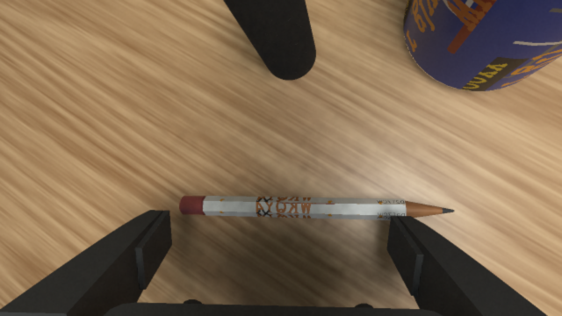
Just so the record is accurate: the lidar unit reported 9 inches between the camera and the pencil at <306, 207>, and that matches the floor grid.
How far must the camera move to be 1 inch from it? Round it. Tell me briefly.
Going by the figure you gave, it's 8 inches.
